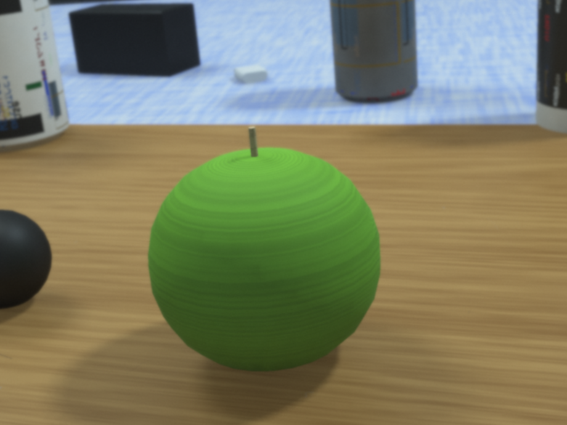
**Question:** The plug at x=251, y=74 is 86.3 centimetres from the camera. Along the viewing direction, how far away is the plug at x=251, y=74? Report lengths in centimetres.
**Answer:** 86.3

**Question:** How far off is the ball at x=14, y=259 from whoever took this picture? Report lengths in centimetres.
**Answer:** 40.9

